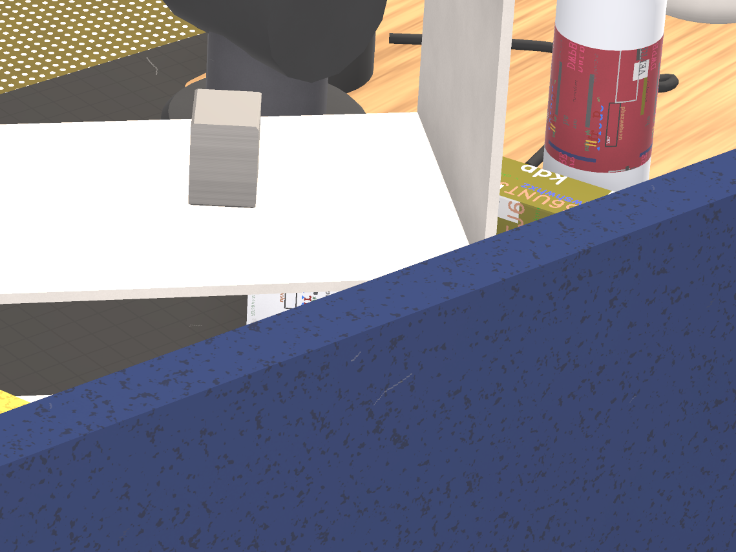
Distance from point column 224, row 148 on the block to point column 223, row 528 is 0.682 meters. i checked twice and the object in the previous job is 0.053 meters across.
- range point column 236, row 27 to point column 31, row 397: 0.241 meters
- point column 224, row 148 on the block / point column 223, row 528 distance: 0.682 meters
